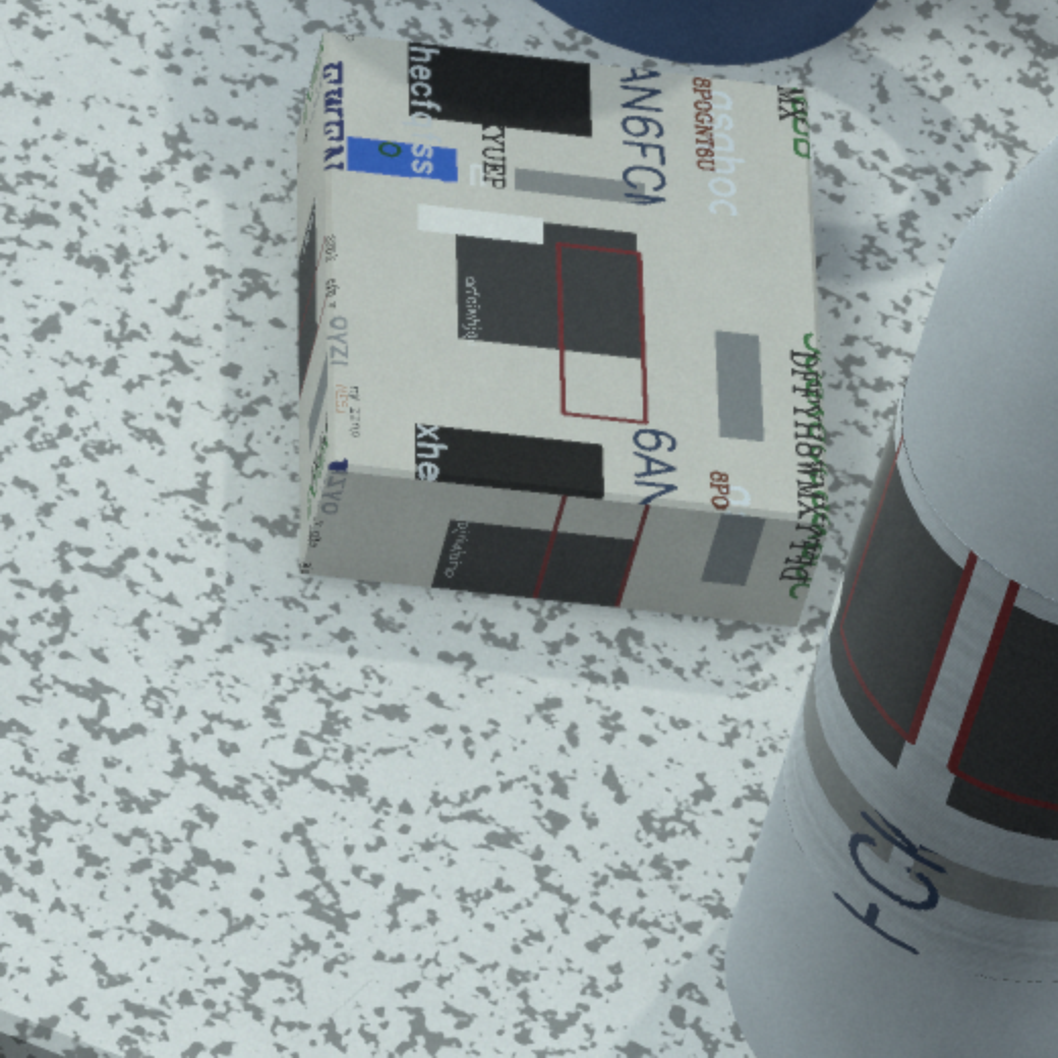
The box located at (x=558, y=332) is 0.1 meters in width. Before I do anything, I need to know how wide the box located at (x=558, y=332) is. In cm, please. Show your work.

Physical span: about 10.0 cm (as stated)
So the width is 10.0 cm.
